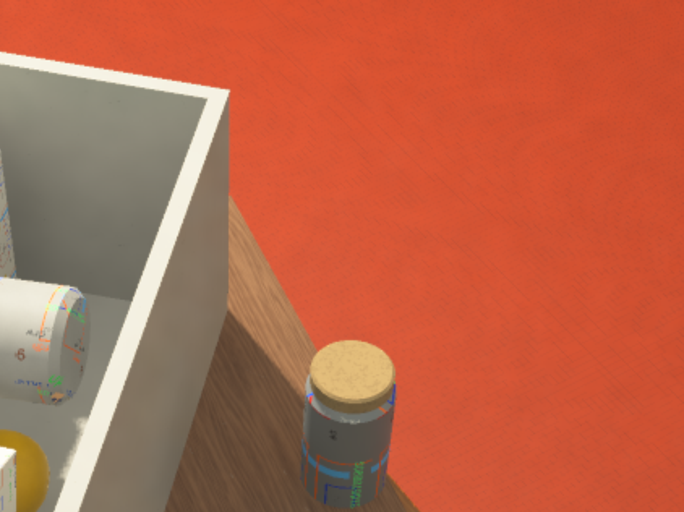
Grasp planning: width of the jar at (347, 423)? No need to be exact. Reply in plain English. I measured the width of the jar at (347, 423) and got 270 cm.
About 6 cm, going by the photo. Is 270 cm a typo?
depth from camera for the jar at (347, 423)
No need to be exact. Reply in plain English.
Its depth is about 110 cm.
